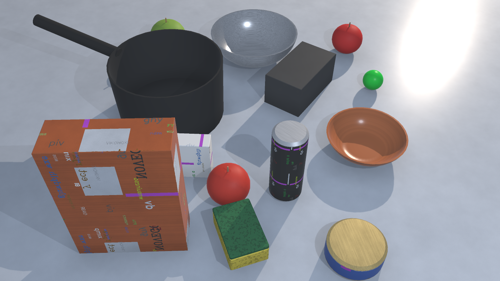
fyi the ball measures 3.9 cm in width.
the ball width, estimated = 3.9 cm
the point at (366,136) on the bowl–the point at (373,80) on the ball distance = 13.6 cm
